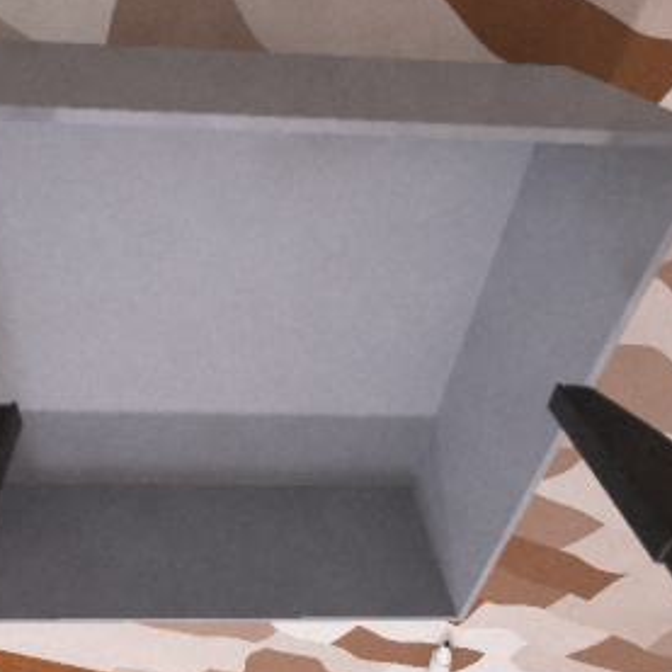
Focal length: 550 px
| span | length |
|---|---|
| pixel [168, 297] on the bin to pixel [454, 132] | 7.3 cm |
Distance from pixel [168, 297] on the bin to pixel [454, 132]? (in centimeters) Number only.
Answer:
7.3
